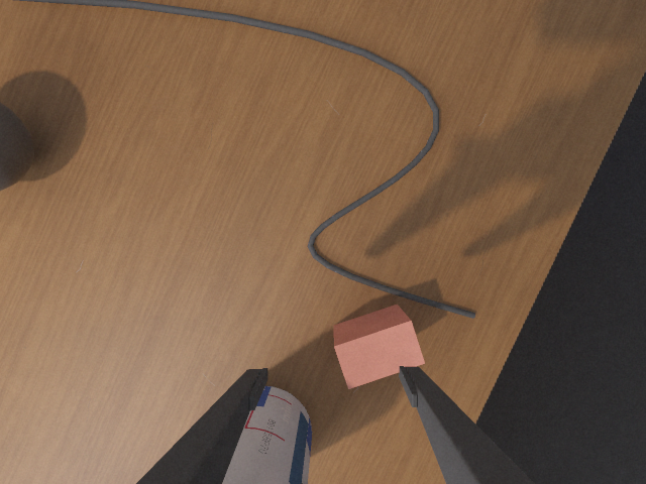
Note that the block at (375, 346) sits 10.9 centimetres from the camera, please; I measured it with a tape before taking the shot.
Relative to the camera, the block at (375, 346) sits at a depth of 10.9 centimetres.
